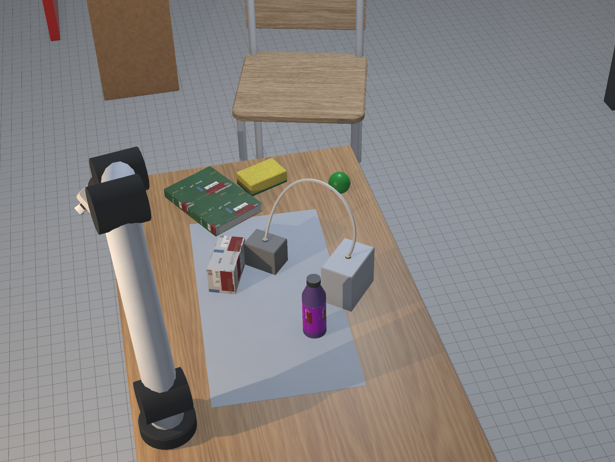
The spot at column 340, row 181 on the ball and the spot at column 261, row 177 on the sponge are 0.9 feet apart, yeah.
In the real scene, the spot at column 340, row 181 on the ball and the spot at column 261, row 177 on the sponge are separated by 0.9 feet, point to point.
